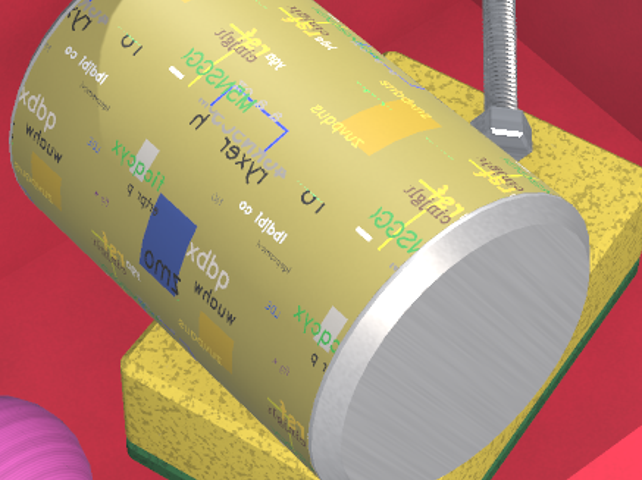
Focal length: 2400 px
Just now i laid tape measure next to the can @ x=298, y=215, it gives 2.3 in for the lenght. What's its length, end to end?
2.3 in
